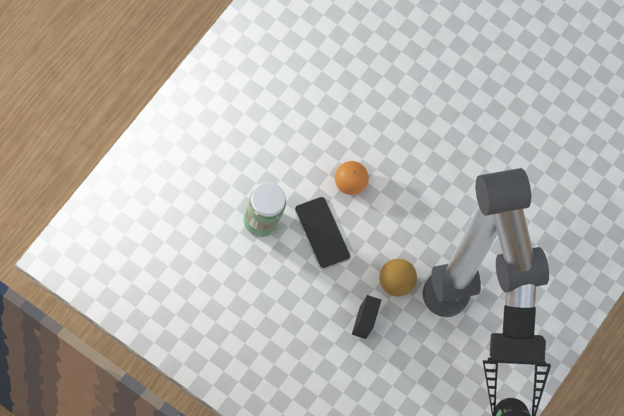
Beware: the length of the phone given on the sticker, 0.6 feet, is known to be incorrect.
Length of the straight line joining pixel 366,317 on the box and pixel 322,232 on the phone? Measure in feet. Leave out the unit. 0.8
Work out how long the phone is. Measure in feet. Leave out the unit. 0.5
